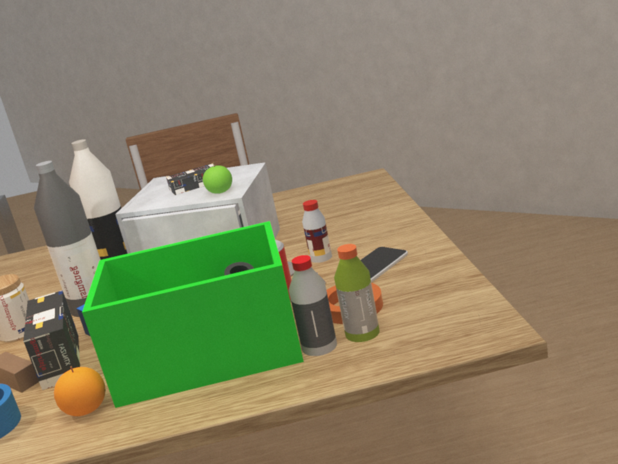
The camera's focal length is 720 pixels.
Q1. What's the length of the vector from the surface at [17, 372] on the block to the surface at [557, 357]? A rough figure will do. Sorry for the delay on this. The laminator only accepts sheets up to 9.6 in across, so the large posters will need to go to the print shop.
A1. I'd say 68 in.

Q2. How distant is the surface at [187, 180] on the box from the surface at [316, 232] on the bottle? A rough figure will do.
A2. 12 in or so.

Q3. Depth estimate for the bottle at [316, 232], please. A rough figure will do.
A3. It's about 57 in away.

